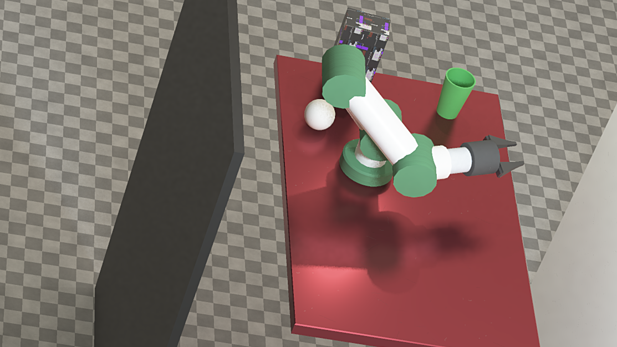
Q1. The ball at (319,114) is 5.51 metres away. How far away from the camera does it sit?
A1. 5.51 metres

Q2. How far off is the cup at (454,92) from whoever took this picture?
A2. 5.65 metres

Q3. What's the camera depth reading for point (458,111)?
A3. 5.71 metres

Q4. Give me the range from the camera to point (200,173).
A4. 5.04 metres

